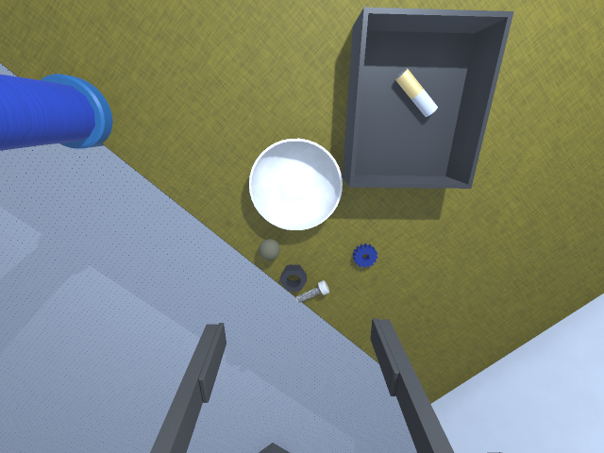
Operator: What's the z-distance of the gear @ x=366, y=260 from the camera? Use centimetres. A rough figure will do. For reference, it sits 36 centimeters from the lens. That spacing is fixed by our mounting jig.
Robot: 36 centimeters.
